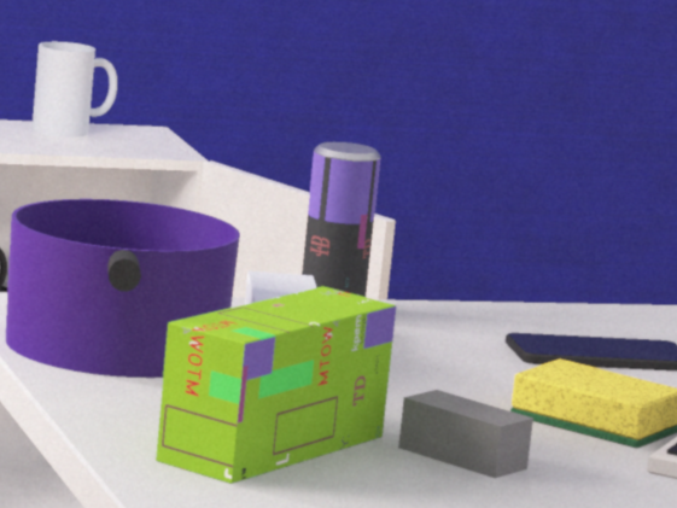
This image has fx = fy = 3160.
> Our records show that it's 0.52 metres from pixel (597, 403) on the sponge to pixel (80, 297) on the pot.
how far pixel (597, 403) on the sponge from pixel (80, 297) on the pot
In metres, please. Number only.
0.52
